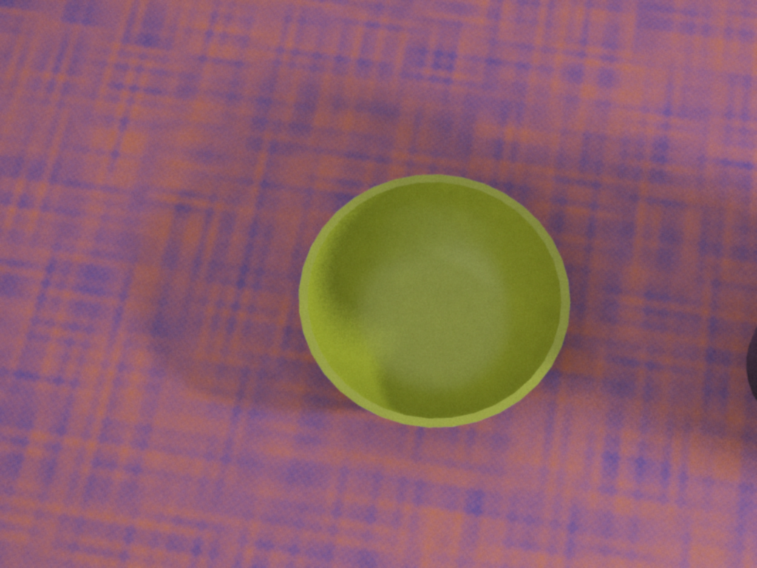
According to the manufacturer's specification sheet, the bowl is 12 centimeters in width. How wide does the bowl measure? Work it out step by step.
Physical size = 12.0 cm (from the question)
No estimate is needed, so the answer is 12.0 cm.
